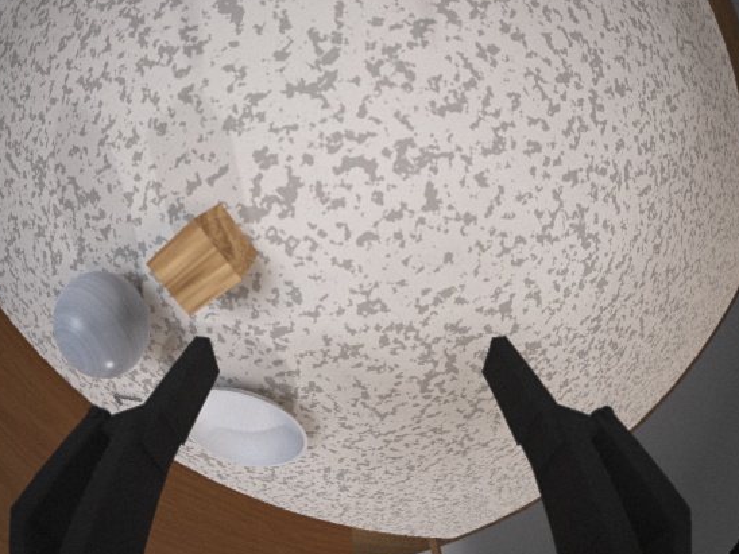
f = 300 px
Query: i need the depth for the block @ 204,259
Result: 11.8 centimetres
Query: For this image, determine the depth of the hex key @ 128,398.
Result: 19.5 centimetres
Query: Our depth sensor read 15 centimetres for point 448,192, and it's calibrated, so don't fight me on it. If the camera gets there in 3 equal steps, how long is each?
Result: 5 centimetres
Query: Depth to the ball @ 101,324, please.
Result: 10.5 centimetres
